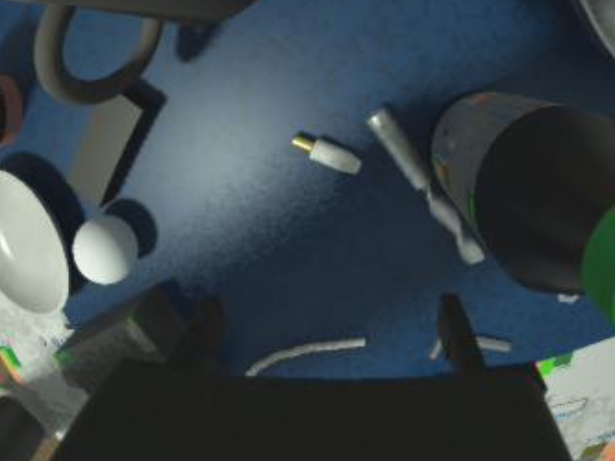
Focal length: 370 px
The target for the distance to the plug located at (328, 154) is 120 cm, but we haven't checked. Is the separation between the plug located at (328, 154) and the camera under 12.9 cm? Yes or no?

No.

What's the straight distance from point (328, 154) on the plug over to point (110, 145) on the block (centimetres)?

Approx. 11.4 cm.

